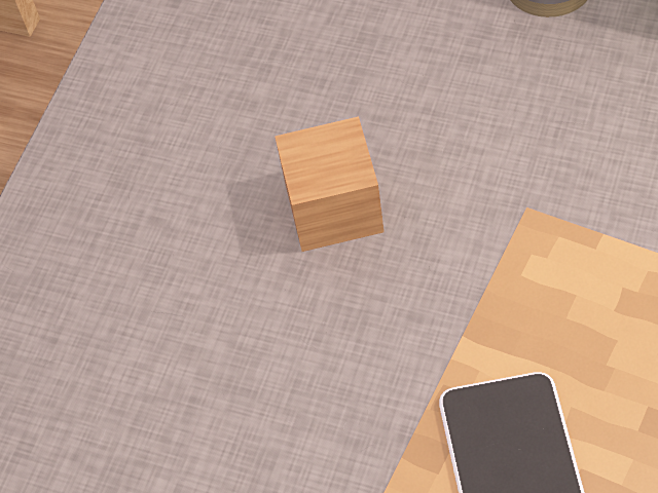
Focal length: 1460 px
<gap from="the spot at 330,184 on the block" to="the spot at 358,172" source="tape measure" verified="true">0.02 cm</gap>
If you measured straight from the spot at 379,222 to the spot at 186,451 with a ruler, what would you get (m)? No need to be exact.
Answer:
~0.21 metres
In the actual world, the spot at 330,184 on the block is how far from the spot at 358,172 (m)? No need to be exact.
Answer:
0.02 cm can't be right. It looks like about 0.02 metres.
